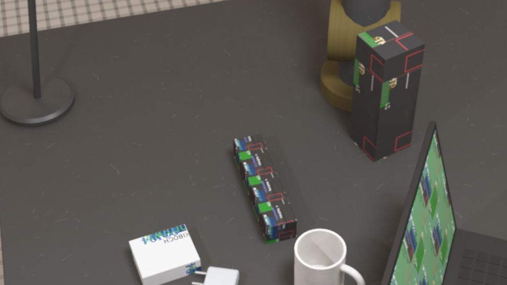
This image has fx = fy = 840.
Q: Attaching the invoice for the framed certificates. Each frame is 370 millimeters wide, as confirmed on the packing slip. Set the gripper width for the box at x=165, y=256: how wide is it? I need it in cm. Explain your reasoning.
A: Depth ~ 116.6 cm
Endpoints: (135, 265), (194, 246)
Apparent size = sqrt((194 - 135)**2 + (265 - 246)**2) = 62 px
True size = depth * apparent size / focal length = 116.6 * 62 / 840 = 8.6 cm
